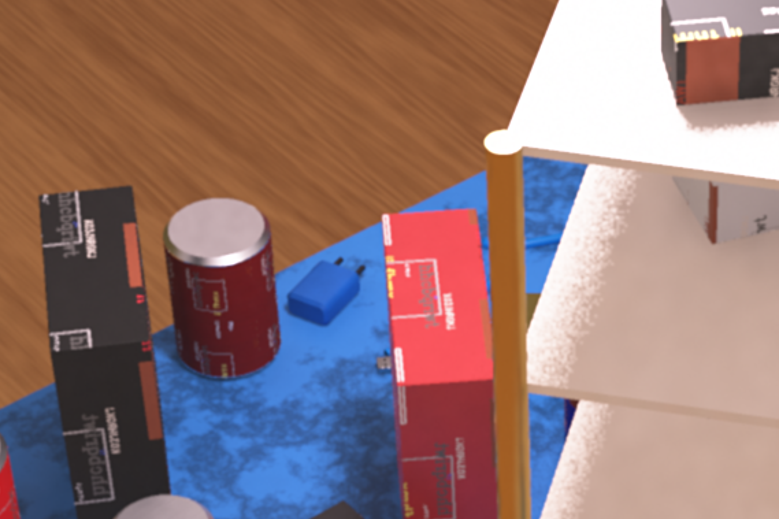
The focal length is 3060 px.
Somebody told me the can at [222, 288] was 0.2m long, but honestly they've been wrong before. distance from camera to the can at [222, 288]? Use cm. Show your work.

Physical size ≈ 12.6 cm
Endpoints: (213, 198), (231, 377)
Size in pixels = sqrt((231 - 213)^2 + (377 - 198)^2) = 180 px
Depth = focal length * physical size / size in pixels = 3060 * 12.6 / 180 = 214.2 cm
